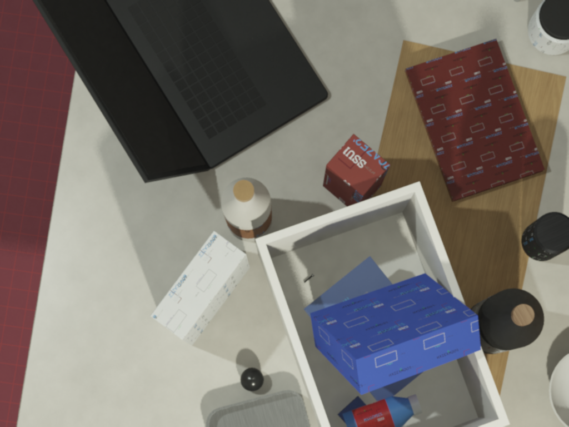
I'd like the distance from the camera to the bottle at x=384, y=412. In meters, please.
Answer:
2.03
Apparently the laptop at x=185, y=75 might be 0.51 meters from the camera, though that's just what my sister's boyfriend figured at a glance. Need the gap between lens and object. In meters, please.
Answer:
2.24
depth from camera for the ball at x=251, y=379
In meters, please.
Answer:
2.15
